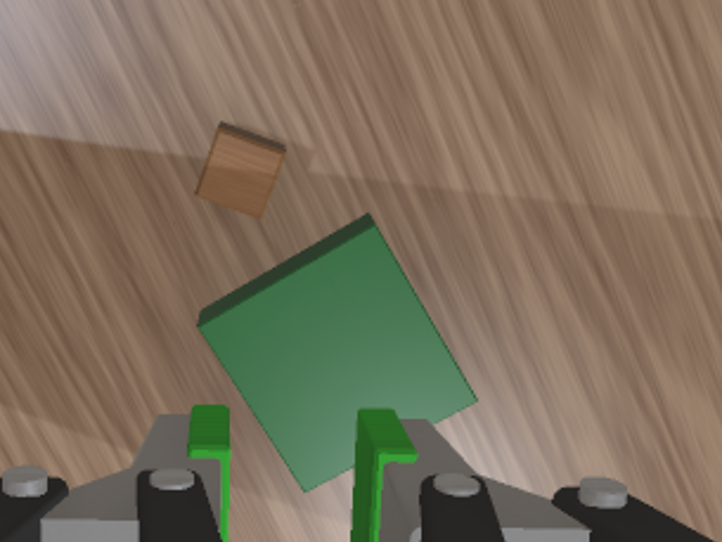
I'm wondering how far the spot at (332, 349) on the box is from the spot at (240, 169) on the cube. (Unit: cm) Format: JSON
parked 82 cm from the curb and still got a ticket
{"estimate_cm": 7.9}

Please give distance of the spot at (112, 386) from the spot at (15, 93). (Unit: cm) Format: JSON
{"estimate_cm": 12.6}

